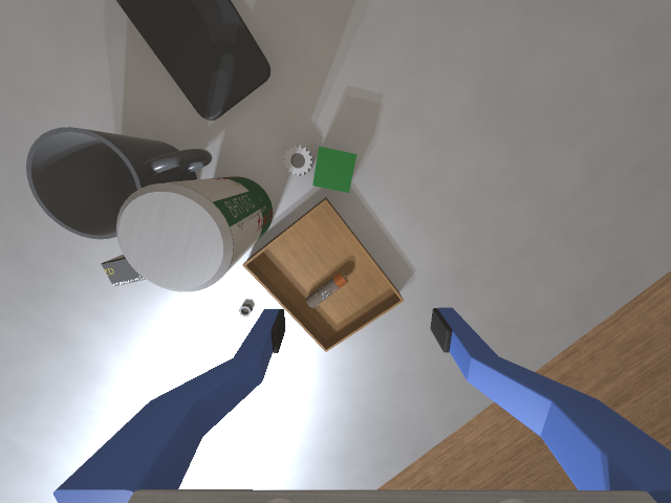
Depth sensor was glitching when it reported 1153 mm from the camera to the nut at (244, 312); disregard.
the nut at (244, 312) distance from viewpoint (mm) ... 296
